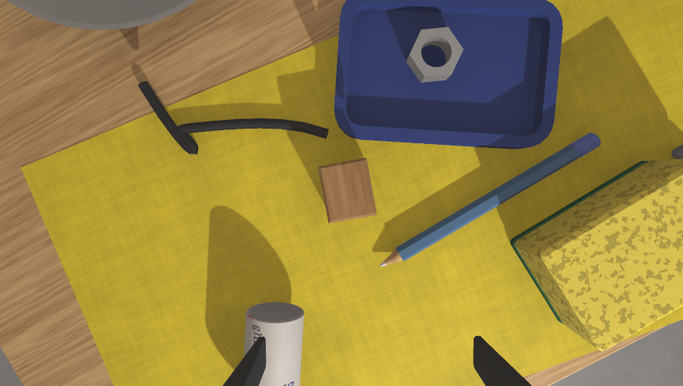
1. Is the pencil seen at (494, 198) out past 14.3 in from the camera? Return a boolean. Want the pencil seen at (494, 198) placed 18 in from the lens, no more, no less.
False
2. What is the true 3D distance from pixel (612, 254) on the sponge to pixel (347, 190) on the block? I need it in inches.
Straight-line distance, pixel (612, 254) on the sponge to pixel (347, 190) on the block: 5.3 in.
